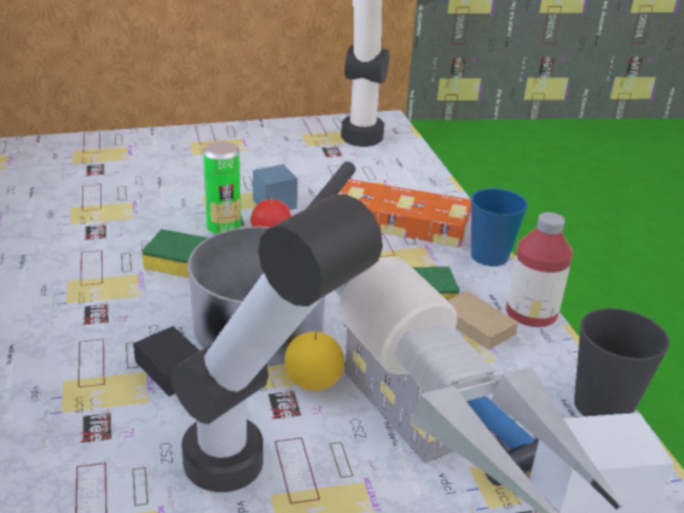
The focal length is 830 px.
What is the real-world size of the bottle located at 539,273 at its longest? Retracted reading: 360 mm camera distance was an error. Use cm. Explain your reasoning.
Depth ≈ 103.1 cm
Edges: (529, 326), (552, 212)
Apparent size = √((552 − 529)² + (326 − 212)²) = 116 px
Real size = depth × apparent size ÷ focal length = 103.1 × 116 ÷ 830 = 14.4 cm
